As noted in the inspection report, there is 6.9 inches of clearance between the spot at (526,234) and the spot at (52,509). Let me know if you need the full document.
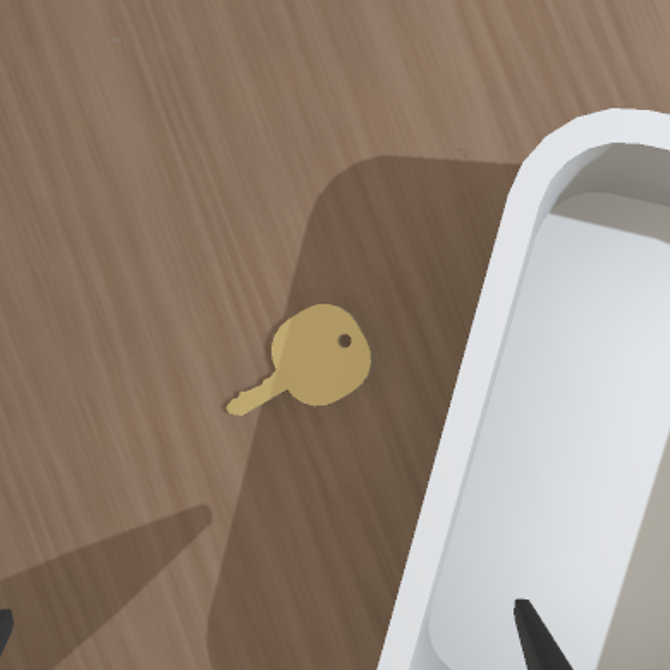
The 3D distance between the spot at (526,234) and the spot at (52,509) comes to 6.9 inches.
